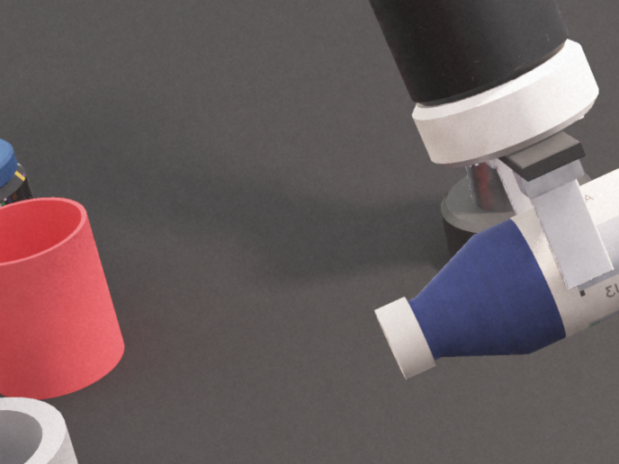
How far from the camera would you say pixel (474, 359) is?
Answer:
1069 mm
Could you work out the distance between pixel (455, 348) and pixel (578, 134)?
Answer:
590 mm
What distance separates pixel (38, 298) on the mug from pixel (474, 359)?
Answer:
256 mm
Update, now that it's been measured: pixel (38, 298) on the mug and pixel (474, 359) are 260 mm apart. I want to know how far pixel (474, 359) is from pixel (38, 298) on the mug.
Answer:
260 mm
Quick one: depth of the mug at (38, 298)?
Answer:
1114 mm
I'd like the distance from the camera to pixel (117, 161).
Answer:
1442 mm
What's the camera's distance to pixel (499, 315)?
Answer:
735 mm
